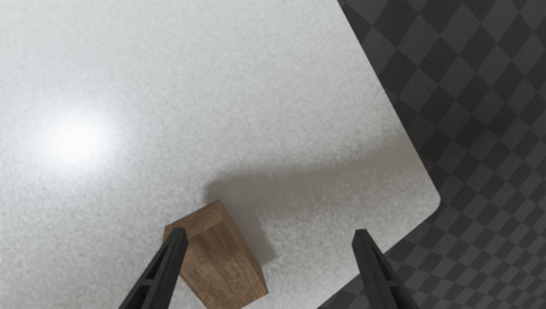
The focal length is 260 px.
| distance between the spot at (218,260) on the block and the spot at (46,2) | 5.7 in |
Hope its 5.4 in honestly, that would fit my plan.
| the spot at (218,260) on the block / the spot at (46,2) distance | 5.7 in |
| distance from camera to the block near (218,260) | 5.9 in |
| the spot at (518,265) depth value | 11.5 in |
